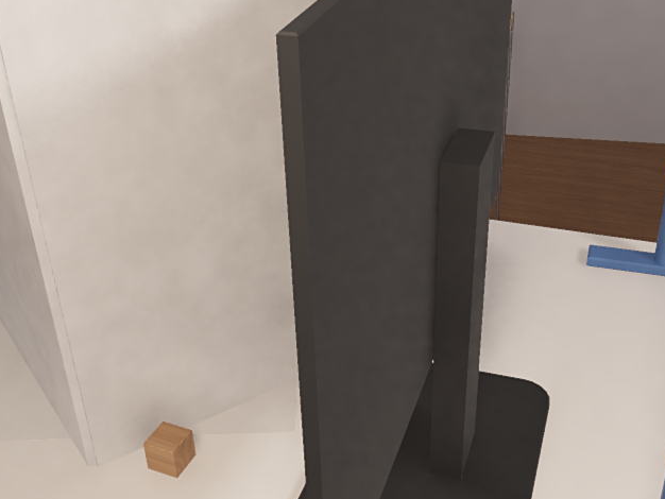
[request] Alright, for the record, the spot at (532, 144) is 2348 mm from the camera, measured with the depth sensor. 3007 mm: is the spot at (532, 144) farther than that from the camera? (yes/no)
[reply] no
